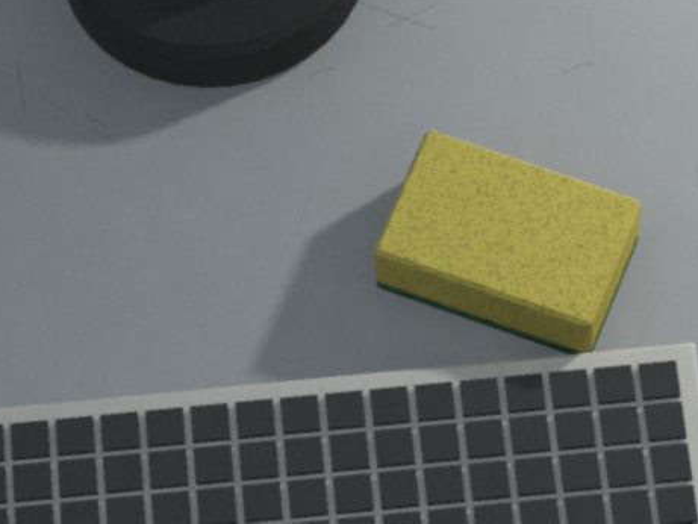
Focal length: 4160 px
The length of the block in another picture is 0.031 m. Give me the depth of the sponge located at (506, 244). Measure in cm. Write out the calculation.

True size ≈ 10.2 cm
Endpoints: (394, 204), (620, 283)
Size in the image = √((620 − 394)² + (283 − 204)²) = 239 px
Distance from the camera = focal length × true size / size in the image = 4160 × 10.2 / 239 = 177.5 cm
